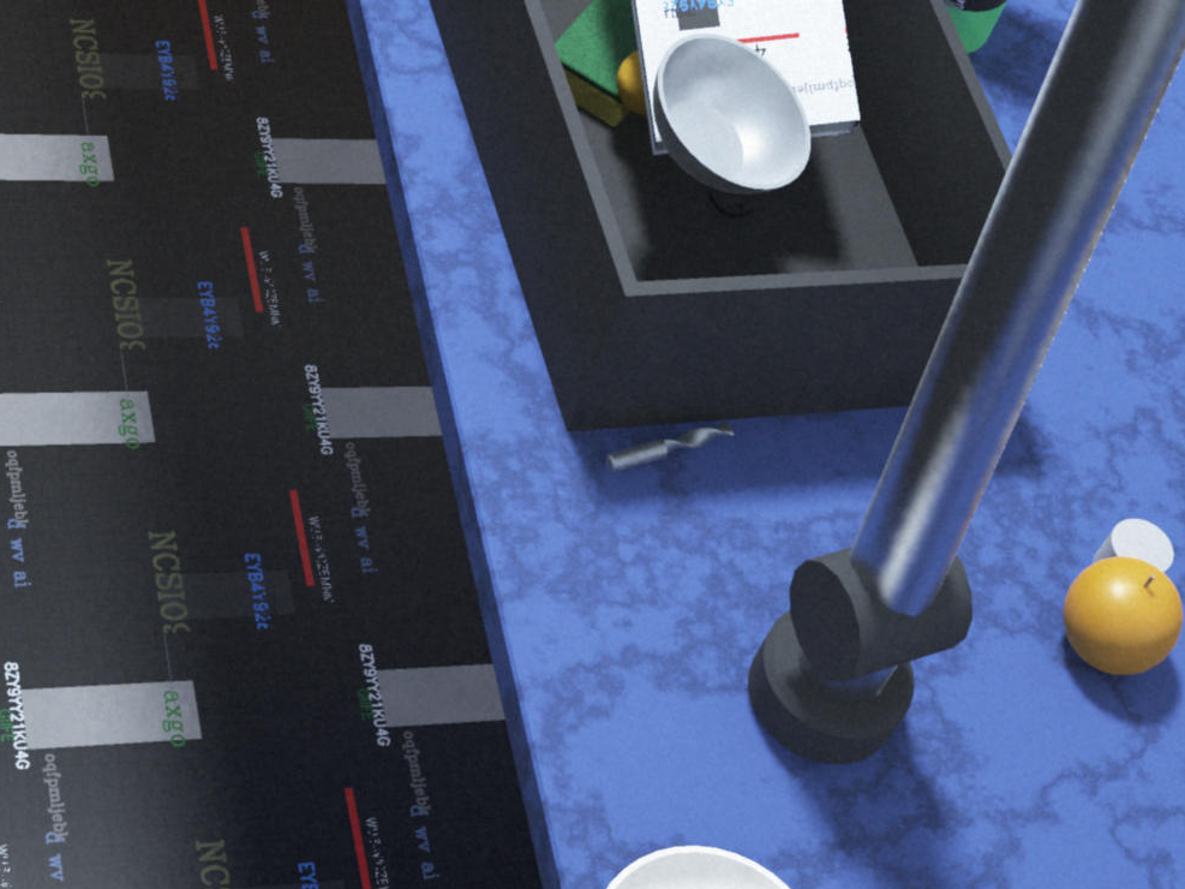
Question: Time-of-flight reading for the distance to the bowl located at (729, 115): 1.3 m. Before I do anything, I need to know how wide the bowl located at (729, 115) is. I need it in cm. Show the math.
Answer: Depth = 130.0 cm, as given
Edges: (665, 54), (790, 180)
Size in pixels = √((790 − 665)² + (180 − 54)²) = 177 px
Focal length ≈ 2810 px
Physical size = depth × size in pixels / focal length = 130.0 × 177 / 2810 = 8.2 cm
